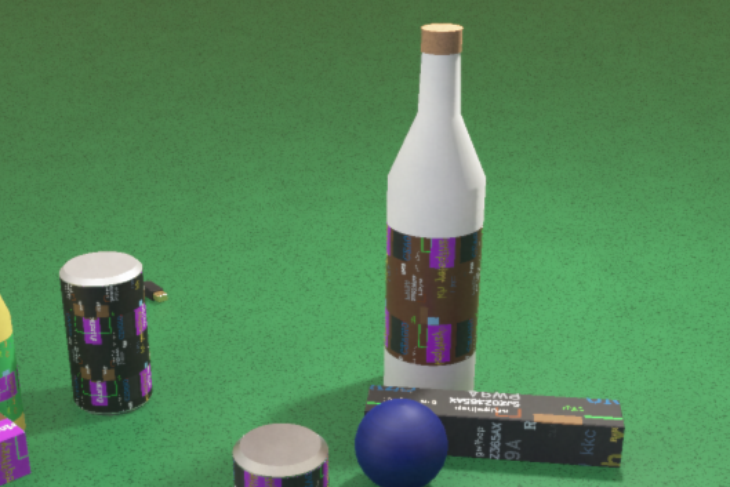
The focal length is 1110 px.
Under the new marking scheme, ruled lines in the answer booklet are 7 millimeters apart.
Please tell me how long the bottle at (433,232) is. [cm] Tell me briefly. Looks like 28.6 cm.
